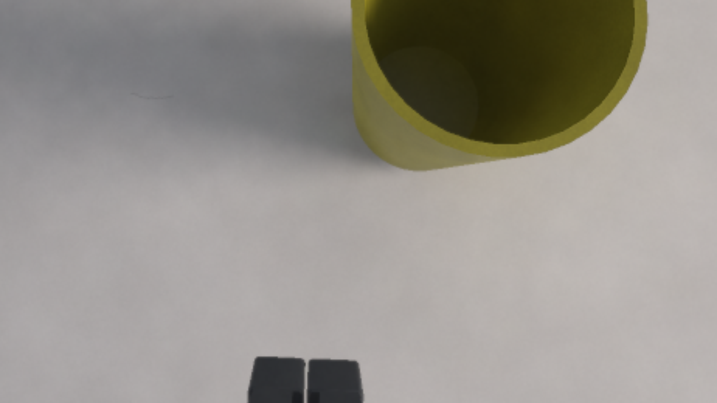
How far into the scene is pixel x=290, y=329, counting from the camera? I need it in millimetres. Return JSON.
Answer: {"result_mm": 256}
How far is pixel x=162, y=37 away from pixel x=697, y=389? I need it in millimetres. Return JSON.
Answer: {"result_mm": 226}
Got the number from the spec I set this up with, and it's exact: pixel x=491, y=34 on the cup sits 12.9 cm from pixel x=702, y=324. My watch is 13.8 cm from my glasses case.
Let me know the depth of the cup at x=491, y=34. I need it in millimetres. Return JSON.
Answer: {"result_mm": 238}
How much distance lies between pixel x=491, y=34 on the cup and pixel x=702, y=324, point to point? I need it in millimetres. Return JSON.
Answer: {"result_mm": 129}
